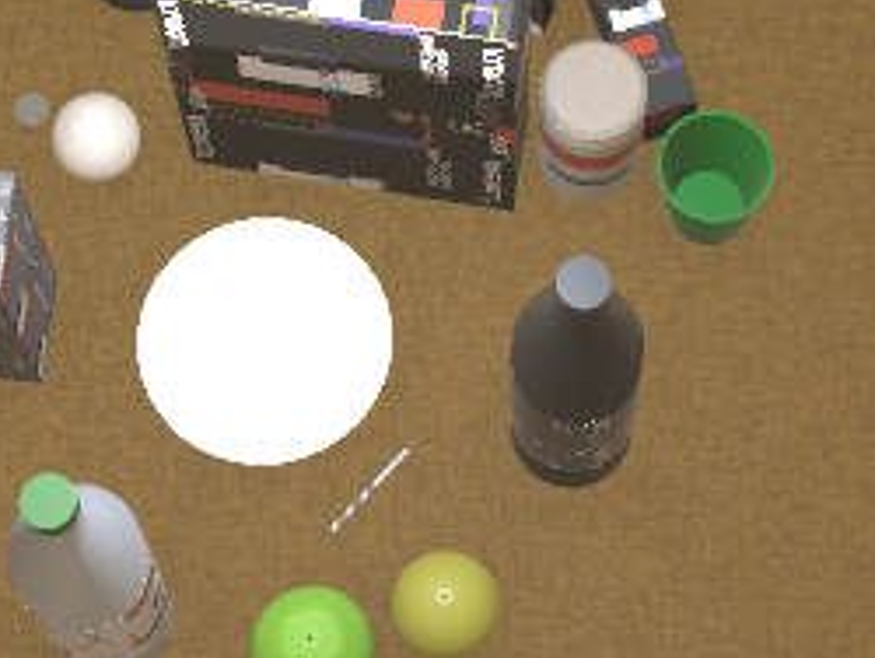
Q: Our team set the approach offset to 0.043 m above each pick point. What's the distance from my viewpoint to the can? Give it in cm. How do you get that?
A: True span ~ 6.2 cm
Endpoints: (540, 120), (642, 120)
Apparent span = 642 - 540 = 102 px
Focal length ~ 3180 px
Depth = focal length * true span / apparent span = 3180 * 6.2 / 102 = 193.3 cm
